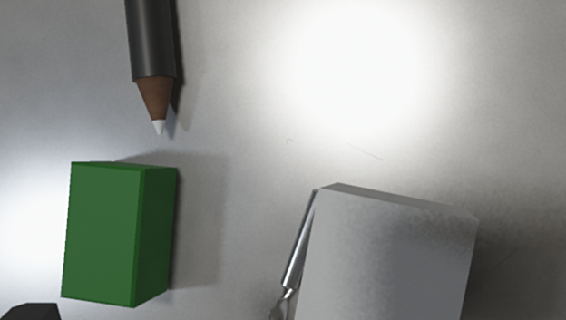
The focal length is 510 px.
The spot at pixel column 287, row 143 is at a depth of 7.5 inches.
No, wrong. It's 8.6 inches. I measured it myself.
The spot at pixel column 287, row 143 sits 8.6 inches from the camera.
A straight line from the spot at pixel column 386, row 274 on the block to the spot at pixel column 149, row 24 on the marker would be 5.4 inches long.
